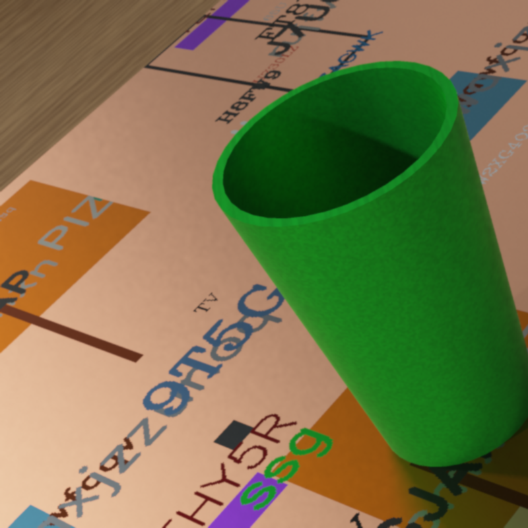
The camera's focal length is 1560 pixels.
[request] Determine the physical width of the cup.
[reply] 5.7 cm.
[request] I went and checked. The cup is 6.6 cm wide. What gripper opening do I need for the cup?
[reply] 6.6 cm.
